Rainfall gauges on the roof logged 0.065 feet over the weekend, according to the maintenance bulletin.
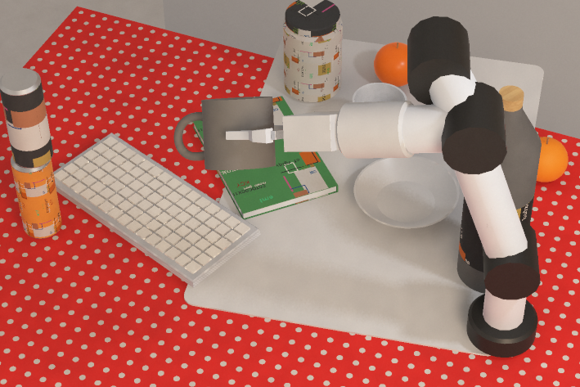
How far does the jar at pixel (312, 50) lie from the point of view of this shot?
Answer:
6.9 feet.
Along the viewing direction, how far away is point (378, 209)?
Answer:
6.6 feet.
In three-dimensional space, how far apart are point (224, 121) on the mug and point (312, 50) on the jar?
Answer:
1.7 feet.
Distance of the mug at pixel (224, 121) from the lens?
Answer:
5.2 feet.
